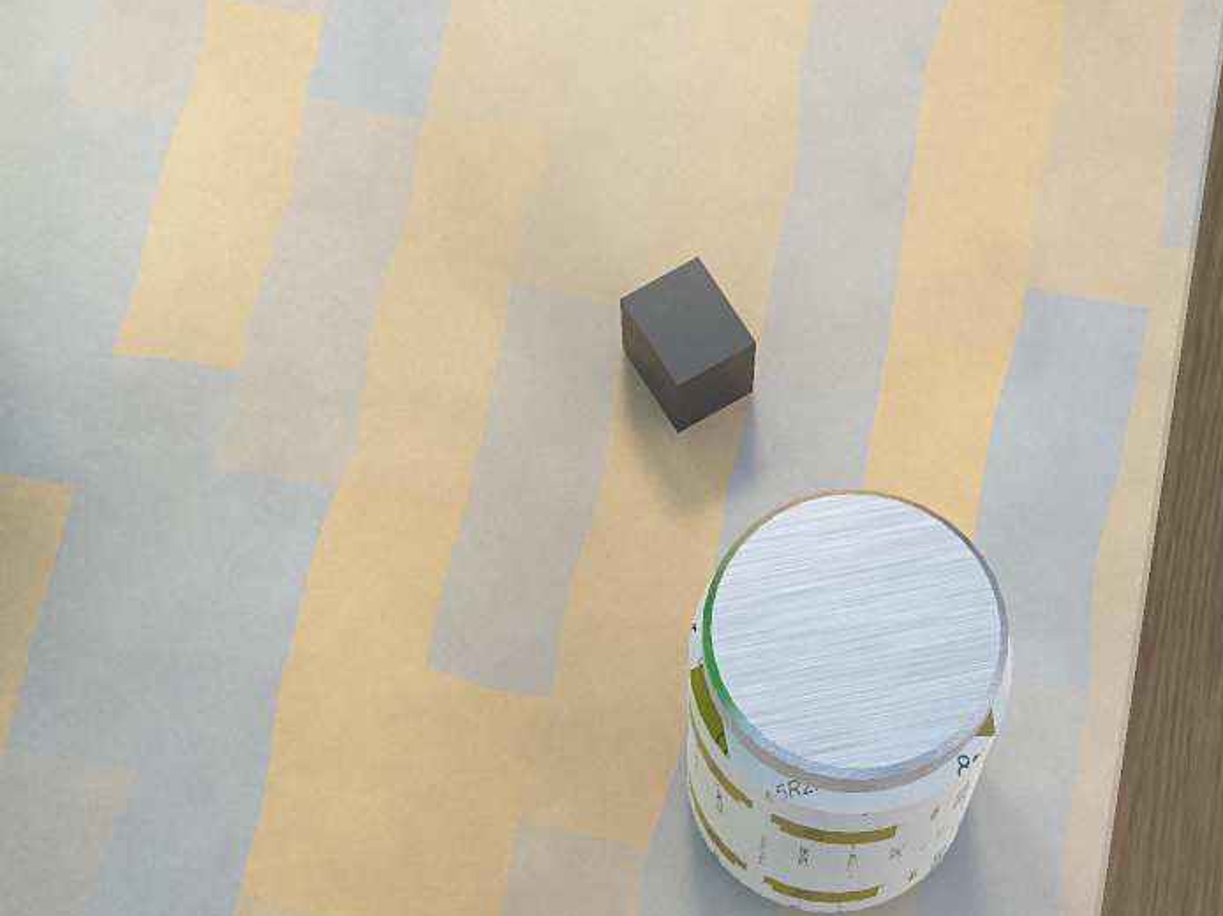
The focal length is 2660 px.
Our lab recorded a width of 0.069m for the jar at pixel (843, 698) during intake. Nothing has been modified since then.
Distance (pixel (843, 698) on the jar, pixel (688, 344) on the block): 0.155m
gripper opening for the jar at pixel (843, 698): 0.069m
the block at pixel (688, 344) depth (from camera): 0.68m
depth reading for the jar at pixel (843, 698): 0.557m
